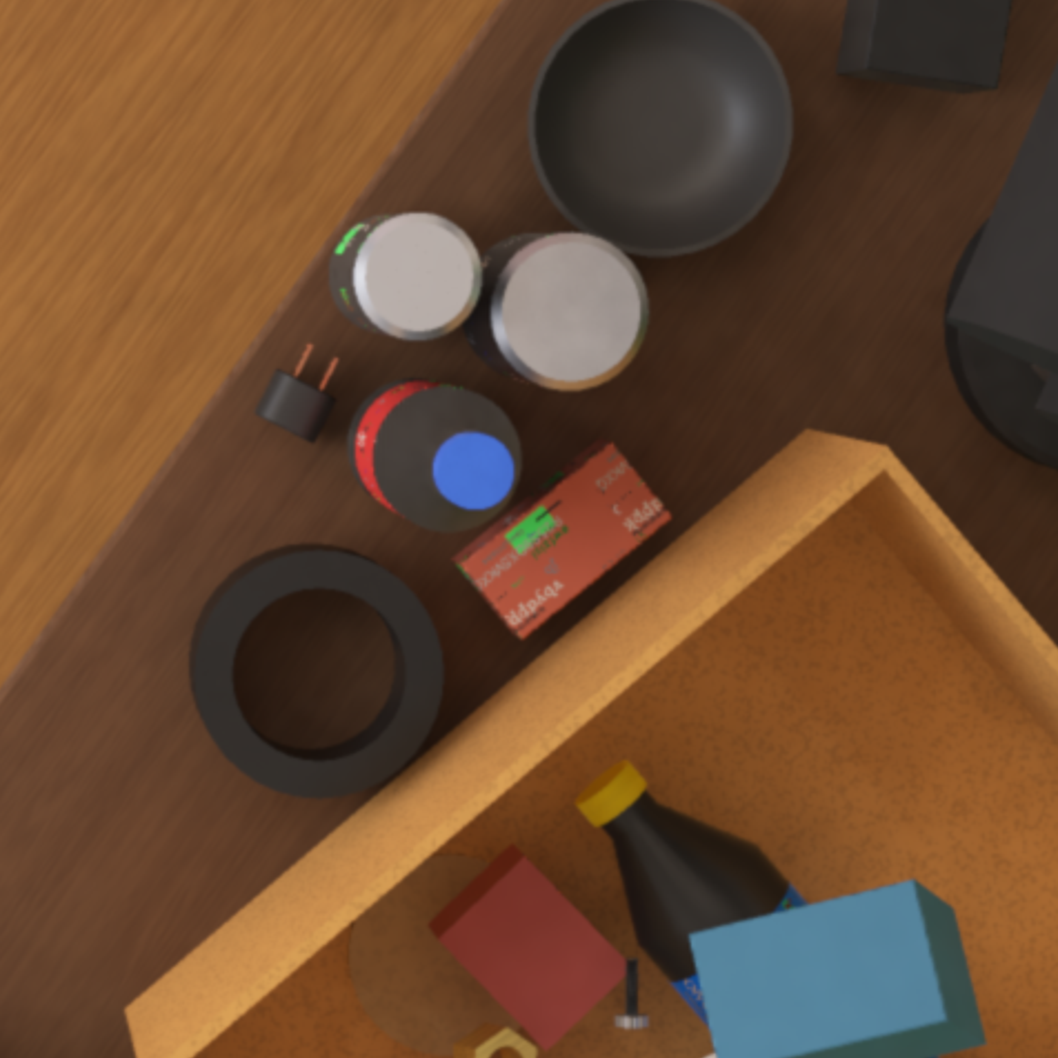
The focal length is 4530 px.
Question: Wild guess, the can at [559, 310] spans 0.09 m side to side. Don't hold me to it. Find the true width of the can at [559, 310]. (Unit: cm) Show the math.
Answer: Depth: about 189.4 cm
Opposite edges: (480, 289), (646, 331)
Apparent span = sqrt((646 - 480)^2 + (331 - 289)^2) = 171 px
Real span = depth * apparent span / focal length = 189.4 * 171 / 4530 = 7.1 cm
